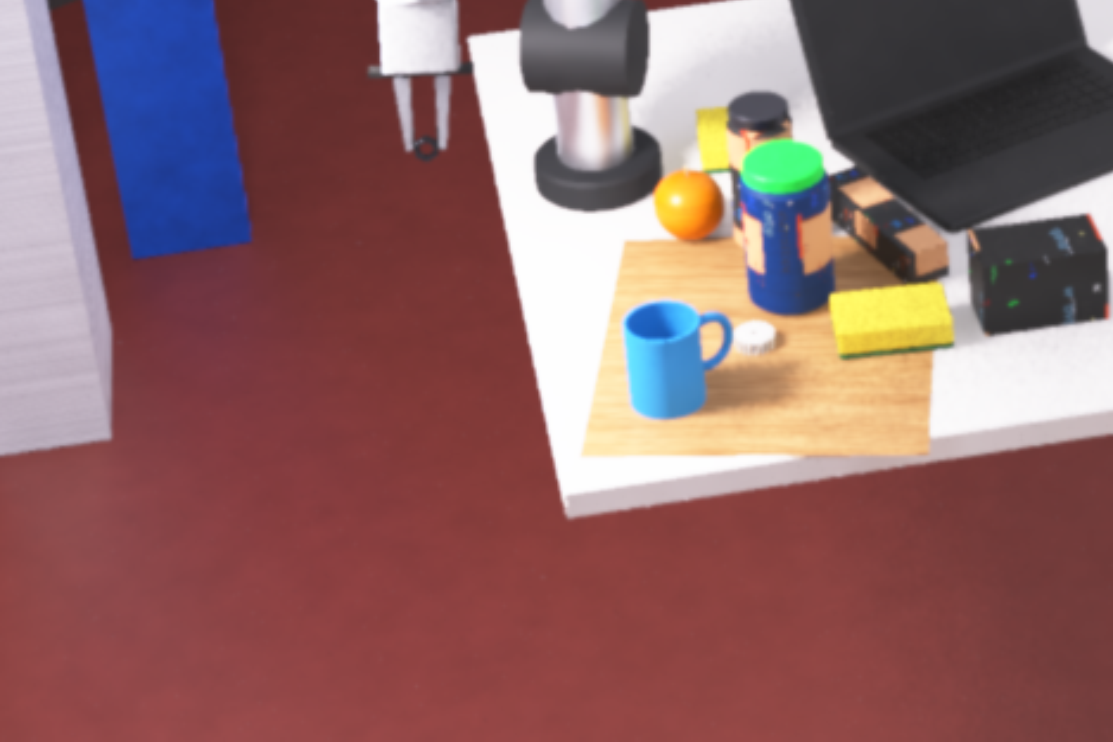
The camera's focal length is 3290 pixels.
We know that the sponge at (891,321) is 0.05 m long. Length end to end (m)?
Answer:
0.05 m.
